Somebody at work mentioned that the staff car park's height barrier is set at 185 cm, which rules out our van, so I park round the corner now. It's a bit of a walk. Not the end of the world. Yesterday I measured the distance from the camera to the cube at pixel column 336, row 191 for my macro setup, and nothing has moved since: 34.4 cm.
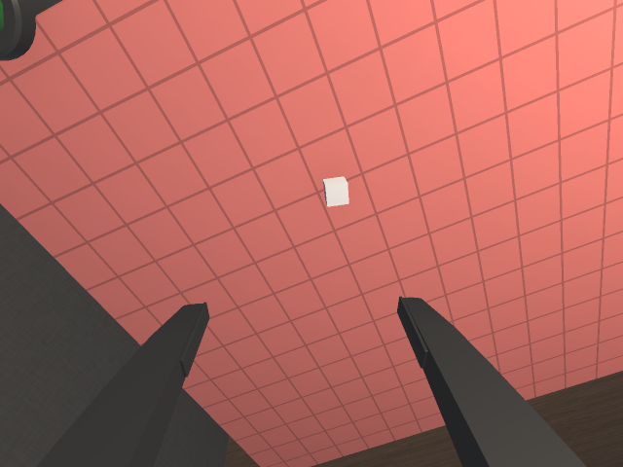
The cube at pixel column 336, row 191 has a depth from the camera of 34.4 cm.
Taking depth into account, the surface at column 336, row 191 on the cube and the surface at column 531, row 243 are 29.9 cm apart.
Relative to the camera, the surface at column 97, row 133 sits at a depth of 32.3 cm.
